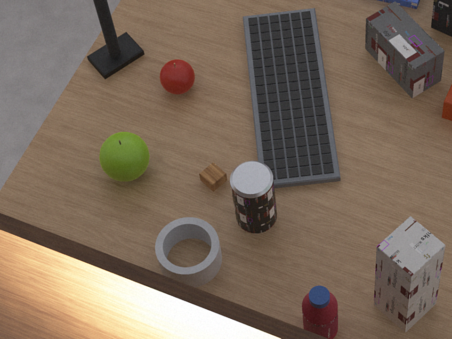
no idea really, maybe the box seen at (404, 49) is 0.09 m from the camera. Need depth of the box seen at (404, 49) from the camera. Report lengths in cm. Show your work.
Actual span: about 15.9 cm
Endpoints: (372, 14), (436, 83)
Apparent span = sqrt((436 - 372)^2 + (83 - 14)^2) = 94 px
Focal length: about 1120 px
Distance from the camera = focal length * actual span / apparent span = 1120 * 15.9 / 94 = 189.4 cm
